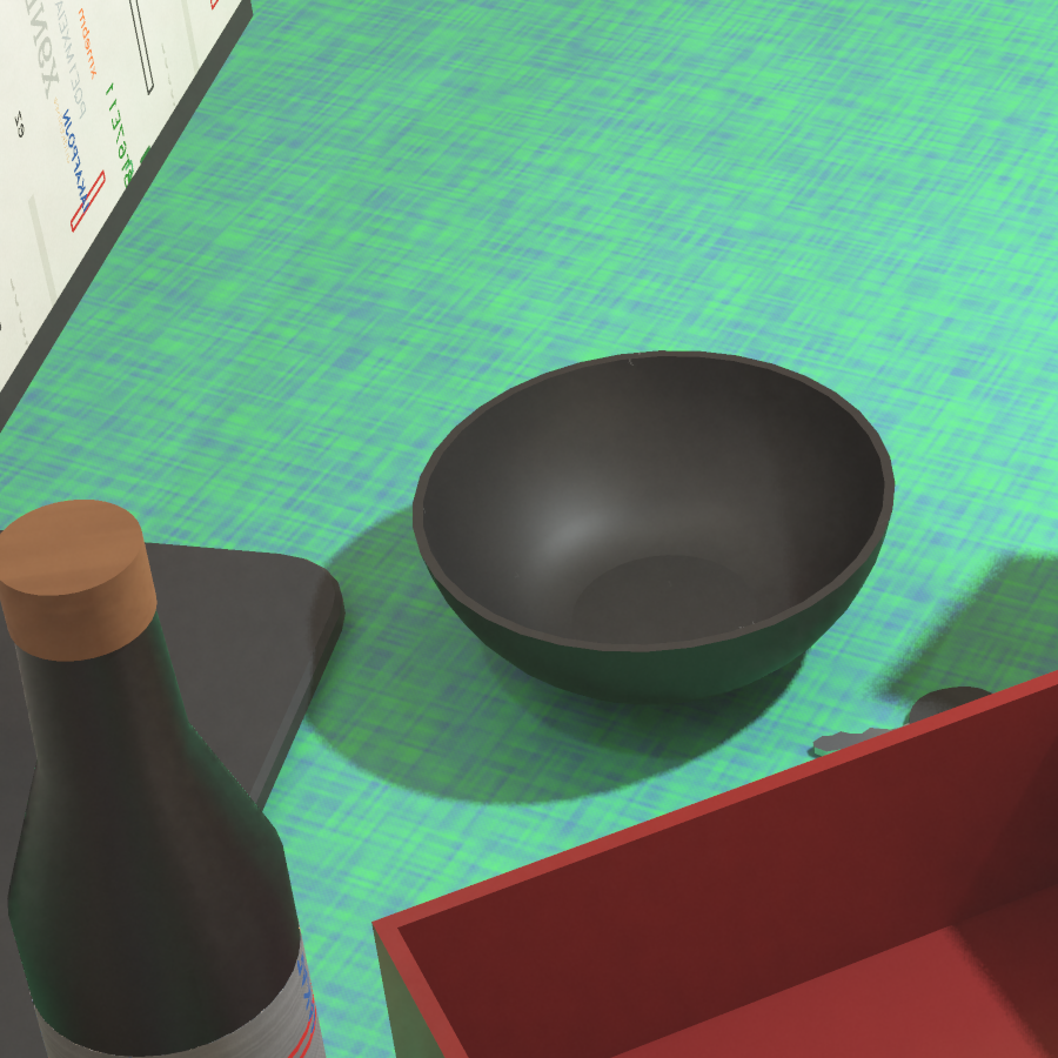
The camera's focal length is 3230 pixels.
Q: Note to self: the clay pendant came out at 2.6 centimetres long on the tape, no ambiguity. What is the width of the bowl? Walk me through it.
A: Depth ≈ 92.0 cm
Opposite edges: (413, 527), (886, 527)
Apparent span = 886 - 413 = 473 px
True span = depth * apparent span / focal length = 92.0 * 473 / 3230 = 13.5 cm
